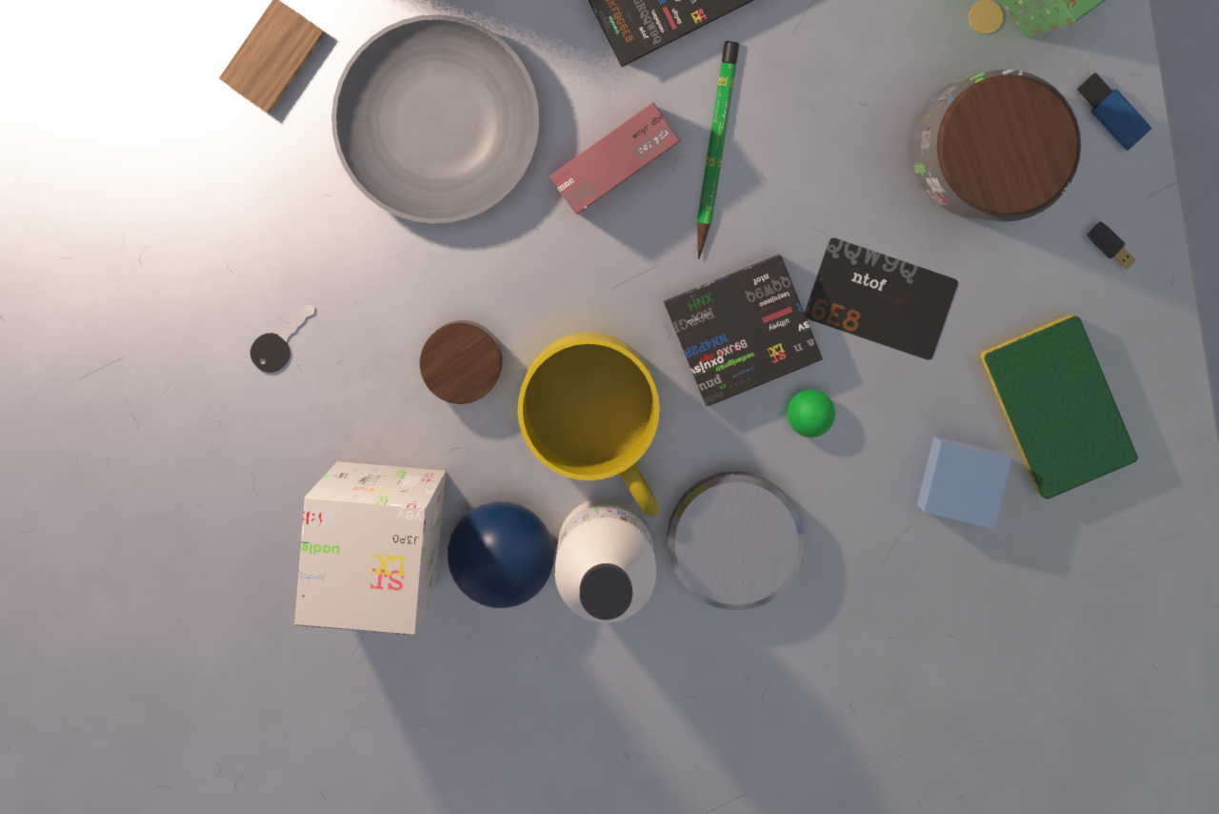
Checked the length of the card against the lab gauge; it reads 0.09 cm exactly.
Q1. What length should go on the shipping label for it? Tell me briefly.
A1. About 0.09 meters, going by the photo. Is 0.09 cm a typo?

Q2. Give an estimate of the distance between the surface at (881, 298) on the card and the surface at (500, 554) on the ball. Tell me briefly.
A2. It comes to 0.29 meters.

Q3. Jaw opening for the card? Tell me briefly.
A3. The card: about 0.05 meters.

